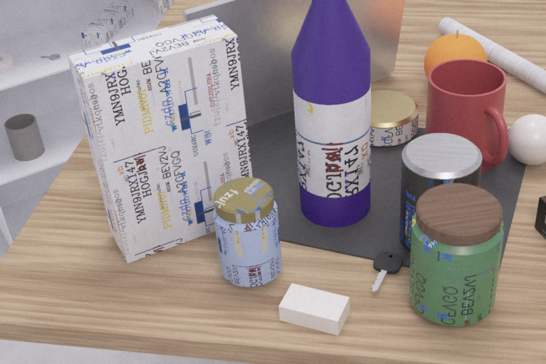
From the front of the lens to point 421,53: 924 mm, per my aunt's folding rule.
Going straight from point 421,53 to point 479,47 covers 115 mm.
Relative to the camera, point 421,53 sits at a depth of 924 mm.
